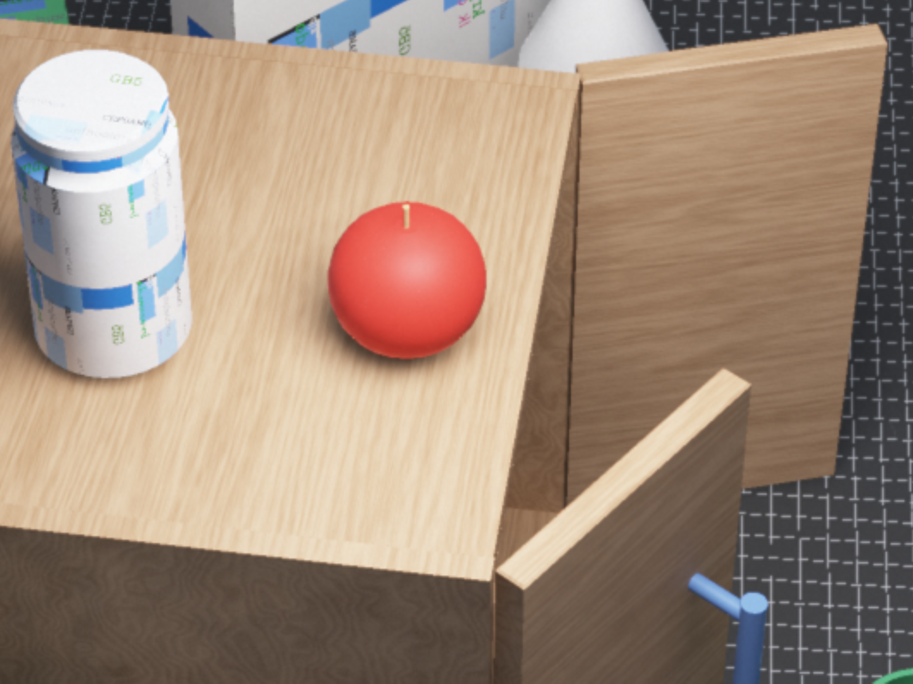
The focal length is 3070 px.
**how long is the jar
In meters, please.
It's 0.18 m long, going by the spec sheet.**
0.18

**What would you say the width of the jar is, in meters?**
0.08

